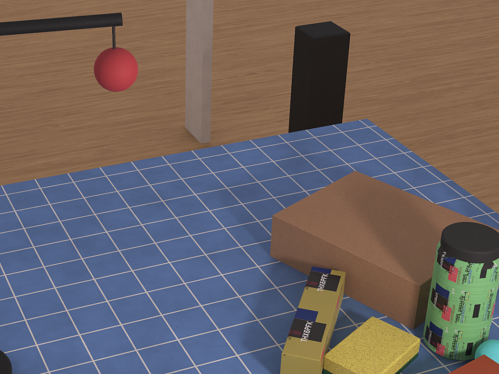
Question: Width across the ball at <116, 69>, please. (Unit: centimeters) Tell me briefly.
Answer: I'd put it at 4.2 centimeters.

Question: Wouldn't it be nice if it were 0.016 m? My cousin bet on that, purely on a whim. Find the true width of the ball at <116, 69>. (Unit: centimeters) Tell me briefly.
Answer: Something like 4.2 centimeters.

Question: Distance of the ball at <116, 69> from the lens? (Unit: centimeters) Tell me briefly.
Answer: That's 91.9 centimeters.

